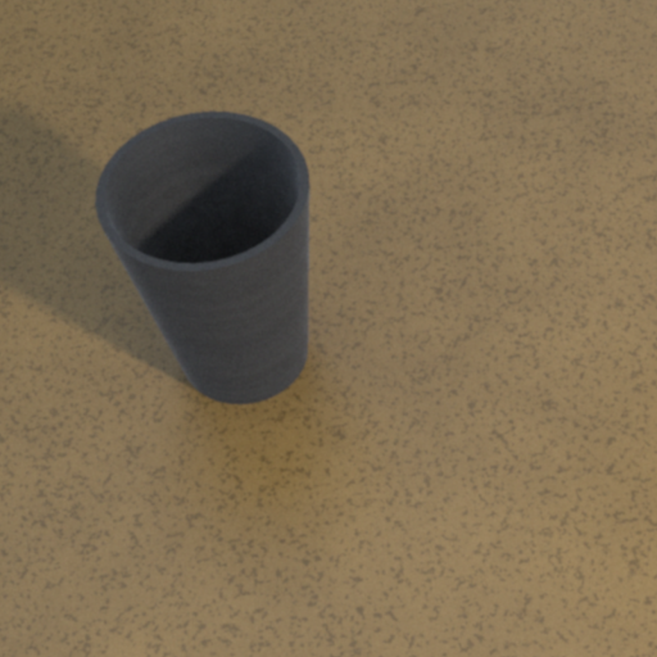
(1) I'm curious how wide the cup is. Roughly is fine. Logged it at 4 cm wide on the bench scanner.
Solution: 4 cm.
